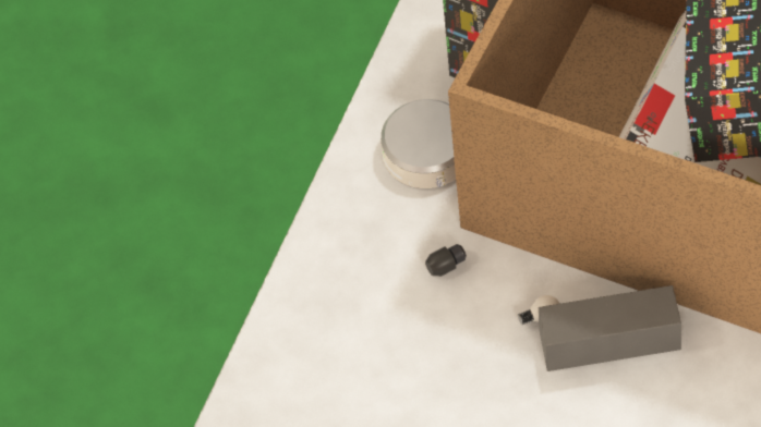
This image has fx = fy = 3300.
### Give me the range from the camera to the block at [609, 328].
~2.96 m

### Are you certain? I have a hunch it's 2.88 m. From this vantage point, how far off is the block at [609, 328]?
~2.96 m

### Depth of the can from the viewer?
~3.1 m

